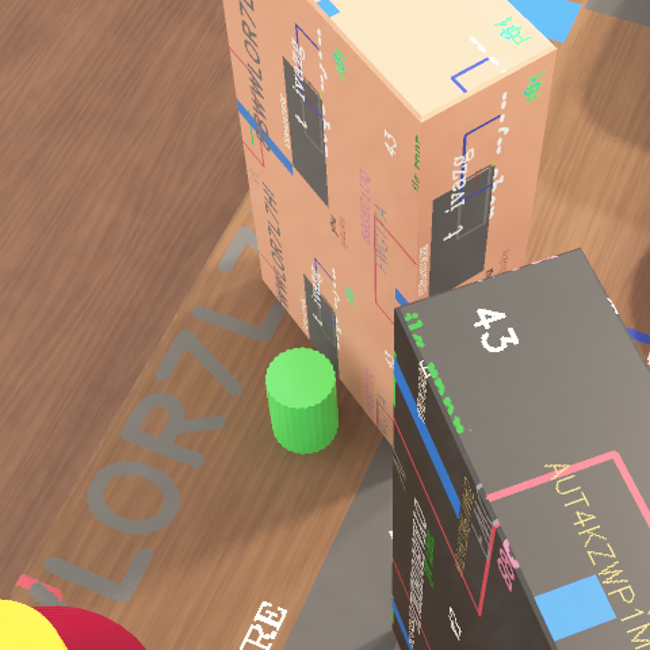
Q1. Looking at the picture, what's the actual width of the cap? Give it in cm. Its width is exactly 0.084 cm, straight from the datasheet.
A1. About 2.1 cm, going by the photo. Is 0.084 cm a typo?

